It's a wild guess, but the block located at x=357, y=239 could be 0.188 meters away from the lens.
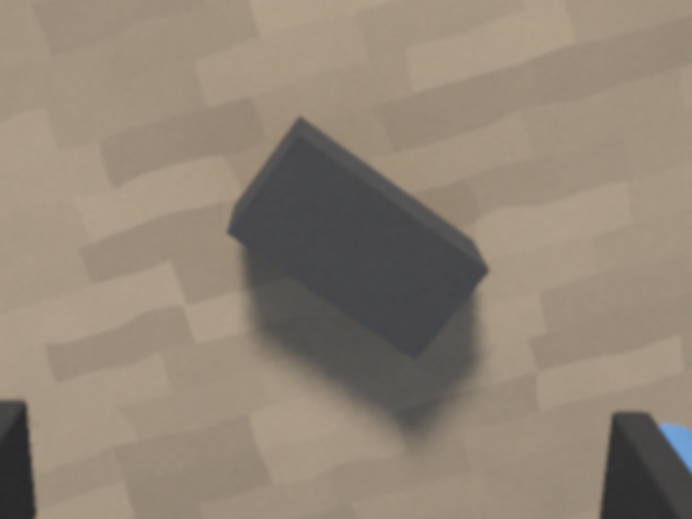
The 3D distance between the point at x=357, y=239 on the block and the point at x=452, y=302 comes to 0.029 meters.
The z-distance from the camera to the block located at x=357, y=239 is 0.221 meters.
